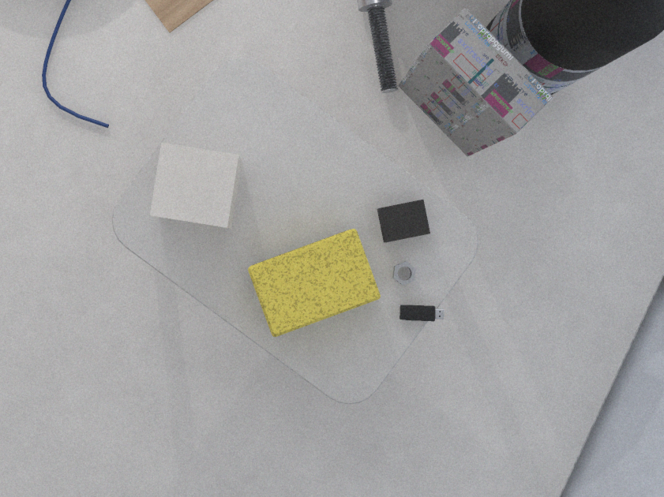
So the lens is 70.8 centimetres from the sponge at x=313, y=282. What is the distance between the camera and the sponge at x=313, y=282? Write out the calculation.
Depth = 70.8 cm (given)
So the depth is 70.8 cm.
